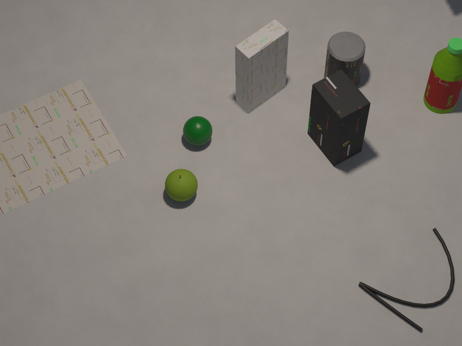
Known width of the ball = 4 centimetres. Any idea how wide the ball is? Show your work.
Real size = 4.0 cm (from the question)
So the width is 4.0 cm.
